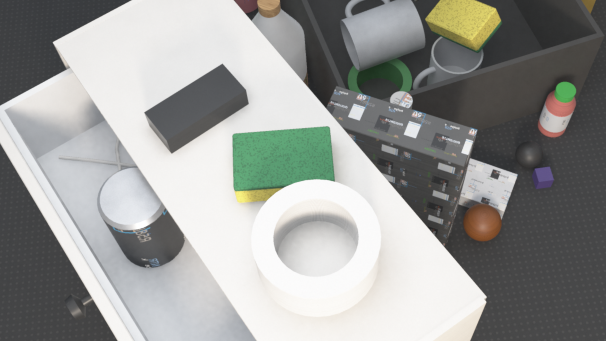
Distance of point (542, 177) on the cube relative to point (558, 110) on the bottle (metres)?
0.107 meters
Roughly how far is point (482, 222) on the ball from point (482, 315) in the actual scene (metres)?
0.136 meters
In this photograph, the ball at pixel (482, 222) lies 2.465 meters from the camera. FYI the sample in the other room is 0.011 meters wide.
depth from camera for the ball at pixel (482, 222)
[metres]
2.465 meters
